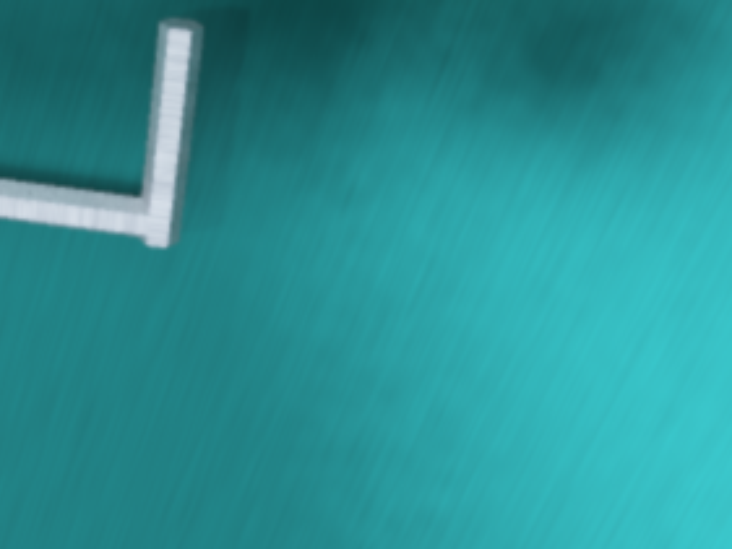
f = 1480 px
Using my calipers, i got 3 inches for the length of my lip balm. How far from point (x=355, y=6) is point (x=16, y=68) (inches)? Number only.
1.9

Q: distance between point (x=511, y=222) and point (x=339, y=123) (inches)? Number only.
1.1

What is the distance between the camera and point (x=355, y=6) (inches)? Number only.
7.8

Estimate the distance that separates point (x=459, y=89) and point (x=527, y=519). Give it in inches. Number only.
2.8

